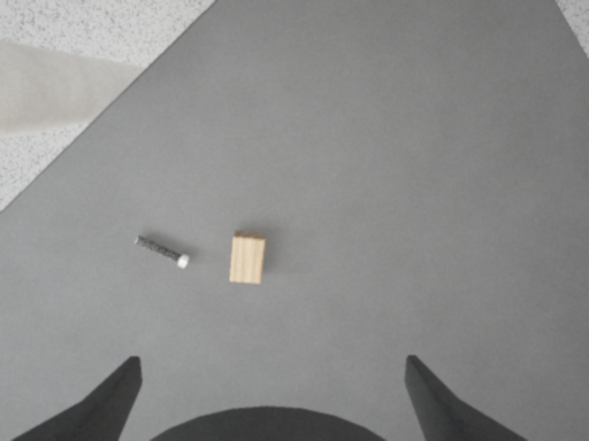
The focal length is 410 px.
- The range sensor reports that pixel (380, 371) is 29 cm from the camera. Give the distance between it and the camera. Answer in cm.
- I'll go with the given 29 cm.
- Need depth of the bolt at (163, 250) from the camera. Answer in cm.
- The depth is 24.8 cm.
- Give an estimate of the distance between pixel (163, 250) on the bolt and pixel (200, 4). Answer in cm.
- 75.9 cm
